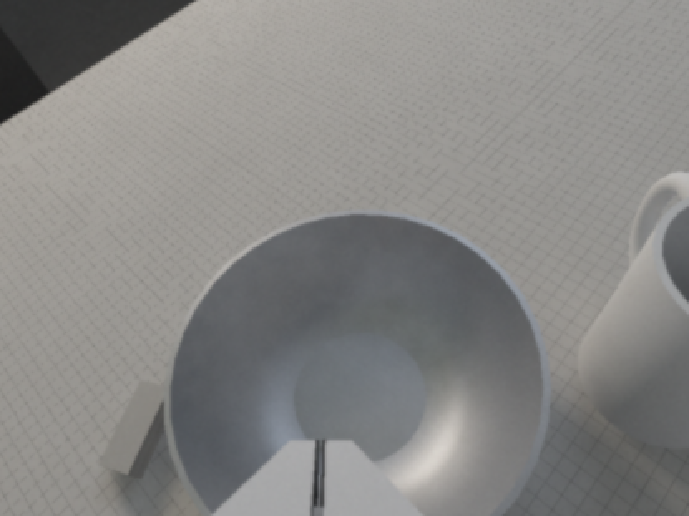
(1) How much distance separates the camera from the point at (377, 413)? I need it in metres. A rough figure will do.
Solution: 0.25
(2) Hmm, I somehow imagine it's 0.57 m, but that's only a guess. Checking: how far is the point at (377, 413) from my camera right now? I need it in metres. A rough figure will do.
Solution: 0.25
